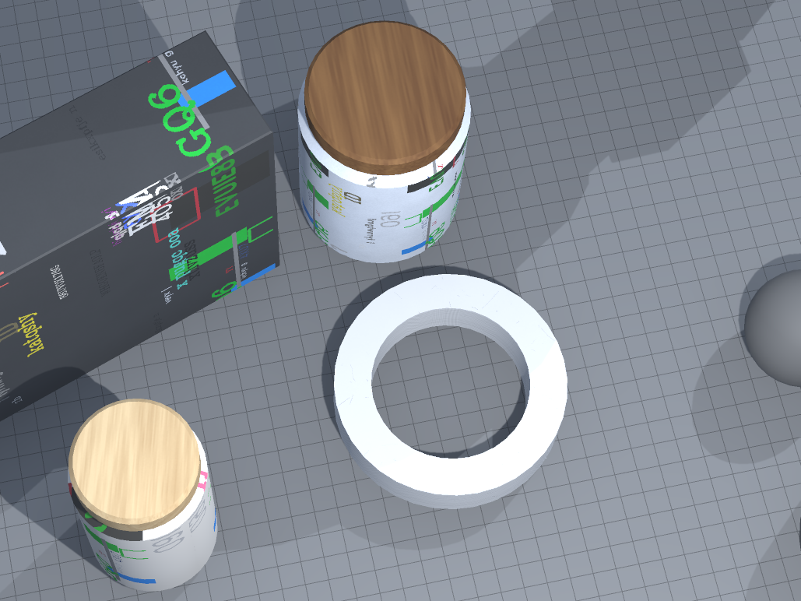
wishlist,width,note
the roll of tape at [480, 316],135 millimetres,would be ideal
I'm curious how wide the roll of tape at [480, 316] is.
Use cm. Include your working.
Distance from the camera ≈ 97.8 cm
Edges: (334, 391), (567, 391)
Size in the image = 567 - 334 = 233 px
Focal length ≈ 2050 px
True size = distance from the camera · size in the image / focal length = 97.8 · 233 / 2050 = 11.1 cm
